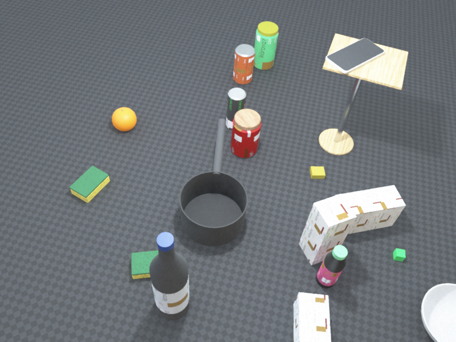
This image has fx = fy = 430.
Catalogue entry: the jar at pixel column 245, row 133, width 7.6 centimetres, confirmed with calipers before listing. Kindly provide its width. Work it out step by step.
Real size = 7.6 cm (from the question)
No estimate is needed, so the answer is 7.6 cm.
